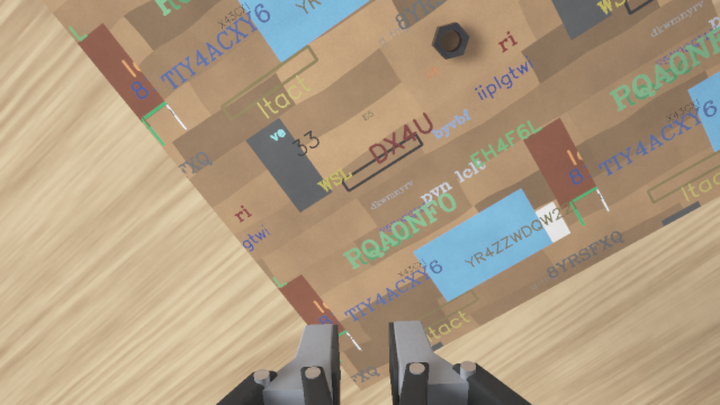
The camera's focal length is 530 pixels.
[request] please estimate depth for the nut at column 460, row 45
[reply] ~266 mm
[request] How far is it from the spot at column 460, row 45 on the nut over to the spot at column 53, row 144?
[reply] ~225 mm
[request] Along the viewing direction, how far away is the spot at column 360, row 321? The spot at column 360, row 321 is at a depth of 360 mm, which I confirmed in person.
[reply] 360 mm
